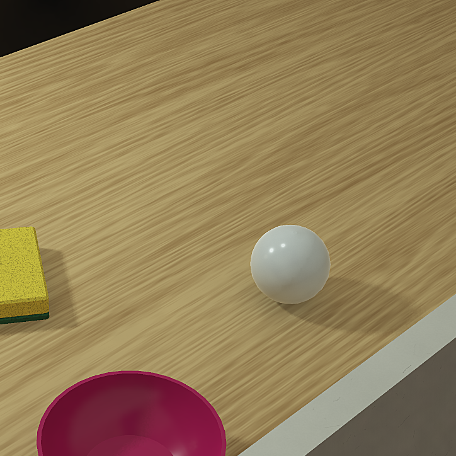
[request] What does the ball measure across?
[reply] 6.5 cm
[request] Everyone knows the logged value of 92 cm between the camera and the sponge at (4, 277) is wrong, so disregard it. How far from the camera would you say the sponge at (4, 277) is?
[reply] 85.3 cm
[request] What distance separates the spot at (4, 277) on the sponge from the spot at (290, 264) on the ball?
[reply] 23.6 cm
